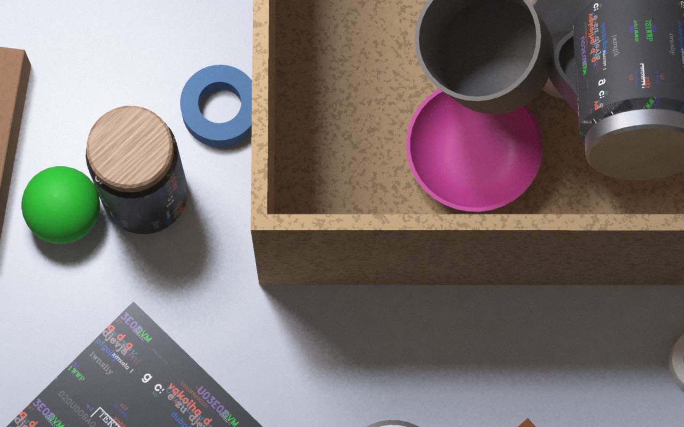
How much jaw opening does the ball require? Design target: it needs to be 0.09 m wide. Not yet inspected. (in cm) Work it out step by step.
Depth: about 155.1 cm
Edges: (24, 220), (95, 189)
Size in pixels = sqrt((95 - 24)^2 + (220 - 189)^2) = 77 px
Focal length: about 2160 px
True size = depth * size in pixels / focal length = 155.1 * 77 / 2160 = 5.5 cm
